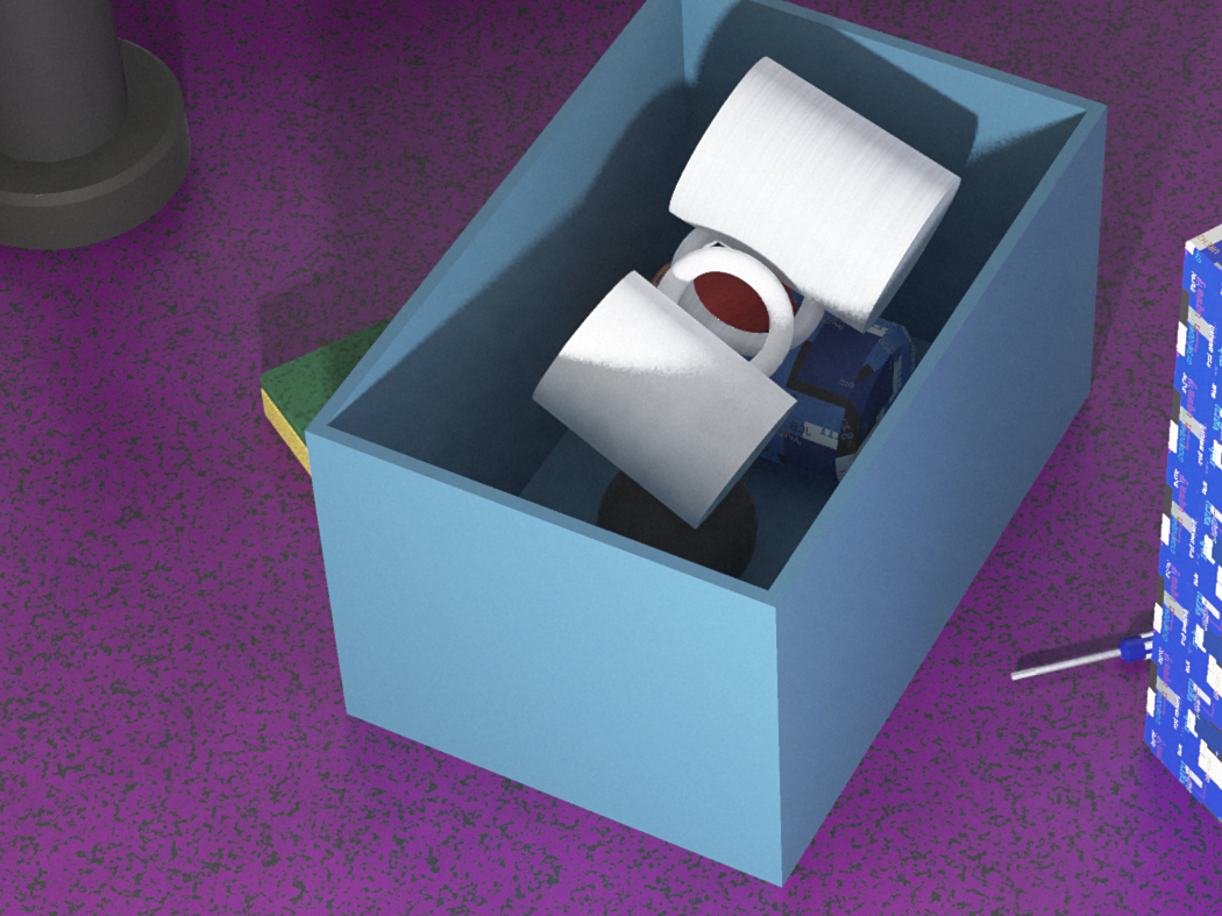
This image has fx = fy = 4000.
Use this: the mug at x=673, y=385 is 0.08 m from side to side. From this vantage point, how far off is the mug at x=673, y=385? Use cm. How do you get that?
Physical size ~ 8.0 cm (as stated)
Edge pixels: (605, 297), (775, 433)
Size in the image = sqrt((775 - 605)**2 + (433 - 297)**2) = 218 px
Distance = focal length * physical size / size in the image = 4000 * 8.0 / 218 = 146.8 cm
